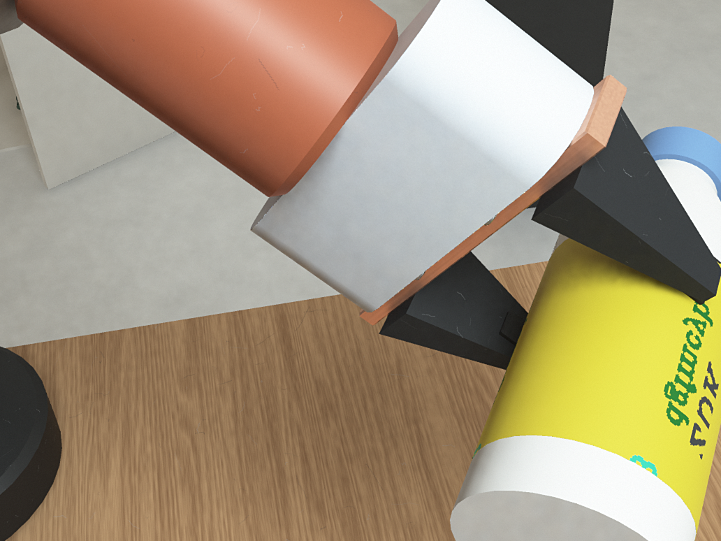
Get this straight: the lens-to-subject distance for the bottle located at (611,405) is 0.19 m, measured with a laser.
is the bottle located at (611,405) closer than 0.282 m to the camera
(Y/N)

Y

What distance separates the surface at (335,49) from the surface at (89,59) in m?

0.047

